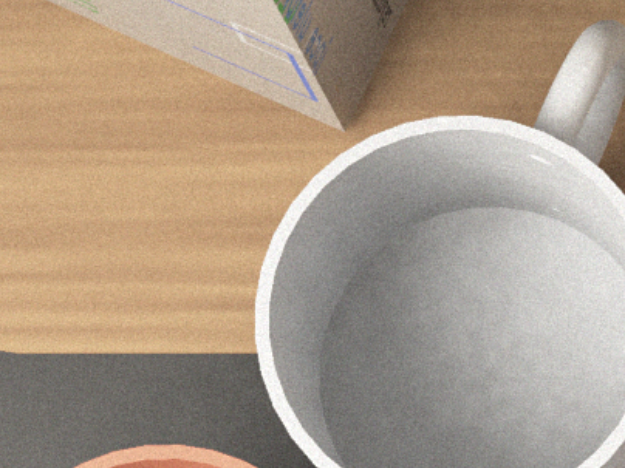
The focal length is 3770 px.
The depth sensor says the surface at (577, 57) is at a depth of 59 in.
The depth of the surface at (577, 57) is 59 in.
